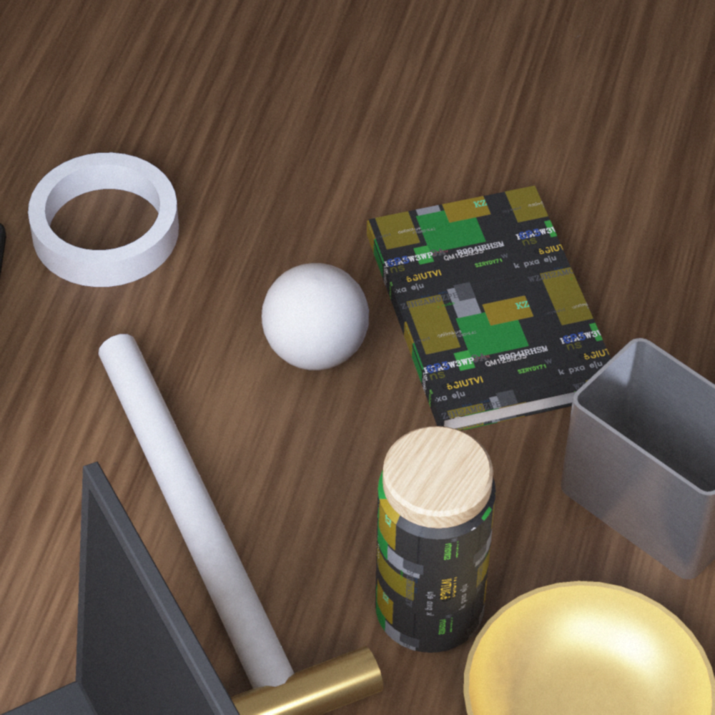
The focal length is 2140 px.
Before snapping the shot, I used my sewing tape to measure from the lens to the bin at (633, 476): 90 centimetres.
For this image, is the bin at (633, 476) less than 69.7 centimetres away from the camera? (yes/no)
no
